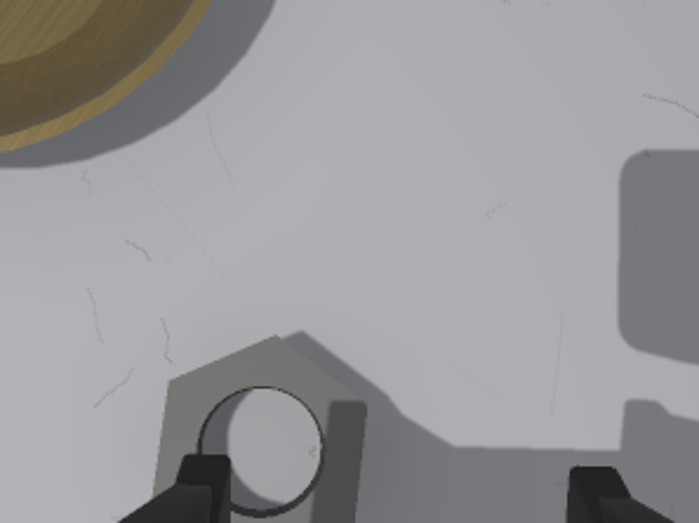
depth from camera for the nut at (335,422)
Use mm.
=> About 233mm
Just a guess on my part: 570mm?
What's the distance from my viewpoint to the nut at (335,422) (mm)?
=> About 233mm
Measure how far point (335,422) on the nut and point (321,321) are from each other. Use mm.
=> About 29mm
